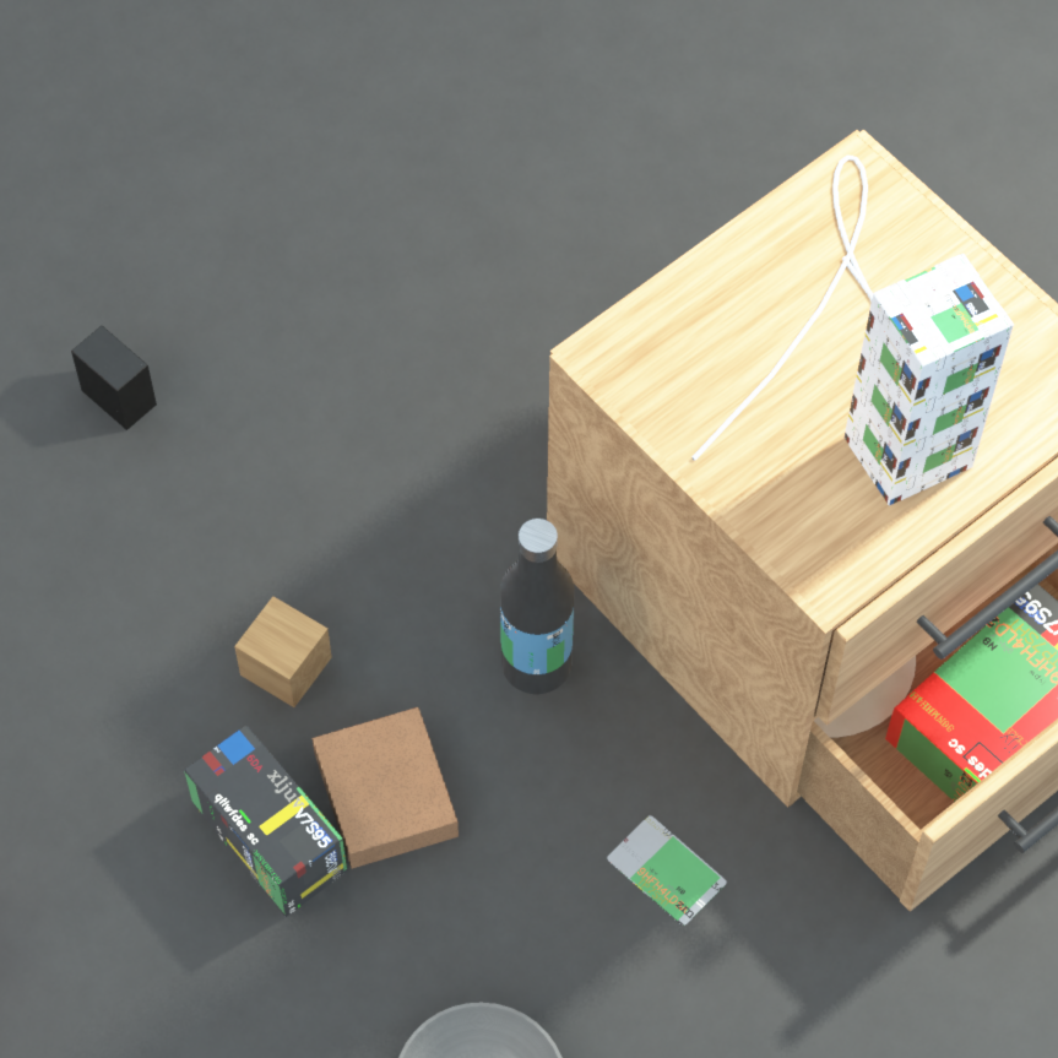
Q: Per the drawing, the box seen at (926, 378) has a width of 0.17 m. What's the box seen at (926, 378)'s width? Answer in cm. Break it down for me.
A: True size = 17.0 cm, as given
So the width is 17.0 cm.
